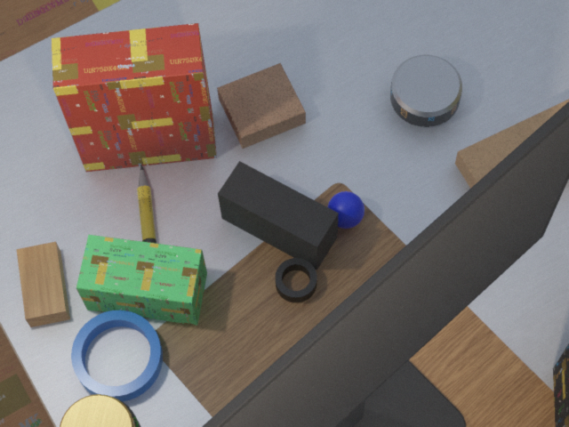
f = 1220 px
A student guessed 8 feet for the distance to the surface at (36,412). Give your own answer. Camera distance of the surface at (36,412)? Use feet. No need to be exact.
7 feet
